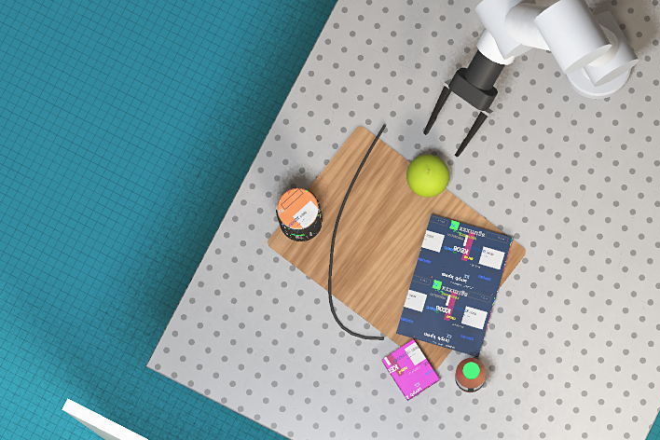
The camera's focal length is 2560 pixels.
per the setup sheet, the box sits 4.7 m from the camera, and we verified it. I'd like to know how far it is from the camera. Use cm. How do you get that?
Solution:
Distance from the camera = 470.0 cm (as stated)
No estimate is needed, so the answer is 470.0 cm.
